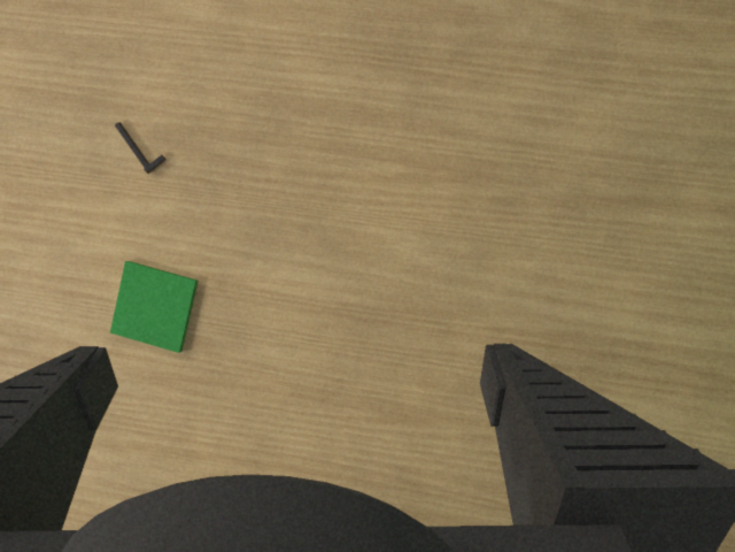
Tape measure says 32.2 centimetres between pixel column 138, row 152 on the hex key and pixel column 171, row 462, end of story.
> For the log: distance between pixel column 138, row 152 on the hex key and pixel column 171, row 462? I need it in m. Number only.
0.322
